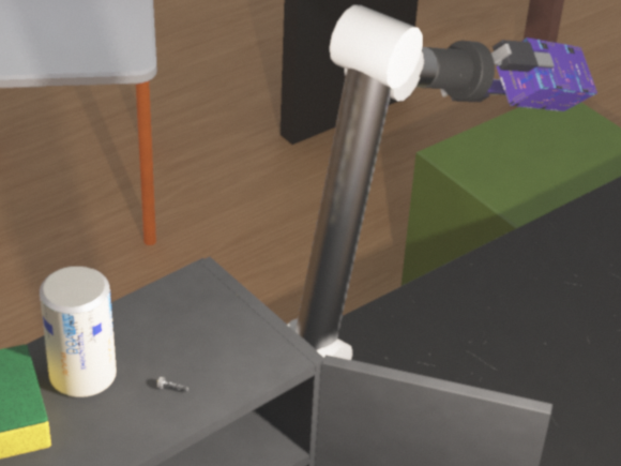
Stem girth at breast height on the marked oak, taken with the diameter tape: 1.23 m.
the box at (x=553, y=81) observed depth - 1.83 m.
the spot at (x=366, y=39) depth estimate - 1.4 m.
